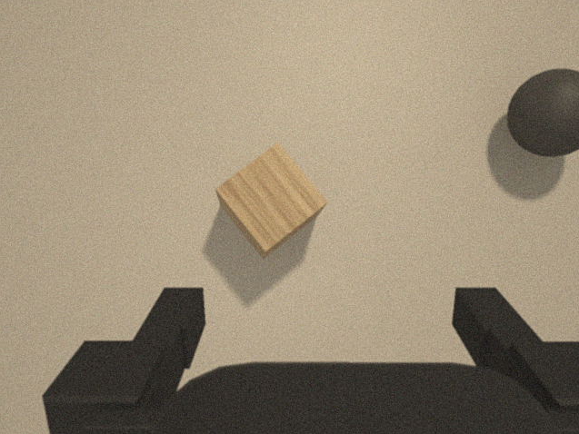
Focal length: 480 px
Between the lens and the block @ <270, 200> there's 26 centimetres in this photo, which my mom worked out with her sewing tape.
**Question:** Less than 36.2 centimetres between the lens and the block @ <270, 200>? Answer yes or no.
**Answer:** Yes.

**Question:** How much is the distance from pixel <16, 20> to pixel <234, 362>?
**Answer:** 26.2 centimetres.

